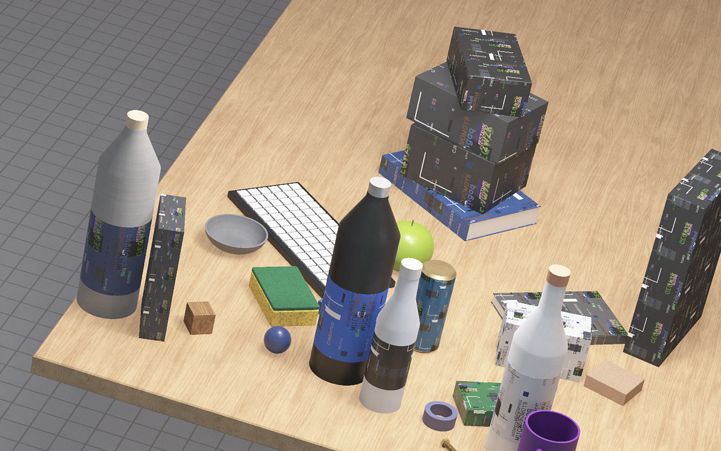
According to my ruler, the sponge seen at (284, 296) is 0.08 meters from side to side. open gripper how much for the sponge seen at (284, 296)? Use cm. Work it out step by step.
Actual size ~ 8.0 cm (as stated)
No estimate is needed, so the answer is 8.0 cm.
